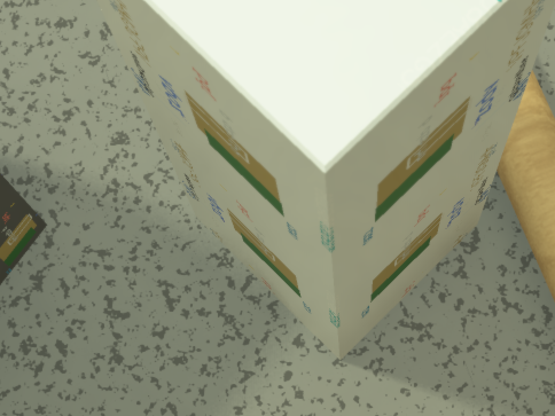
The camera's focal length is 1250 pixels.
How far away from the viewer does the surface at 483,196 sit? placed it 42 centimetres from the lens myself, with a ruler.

42 centimetres

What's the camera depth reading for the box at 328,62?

approximately 24.2 centimetres

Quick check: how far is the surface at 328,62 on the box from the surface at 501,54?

approximately 5.4 centimetres

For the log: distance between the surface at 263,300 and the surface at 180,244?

approximately 3.8 centimetres

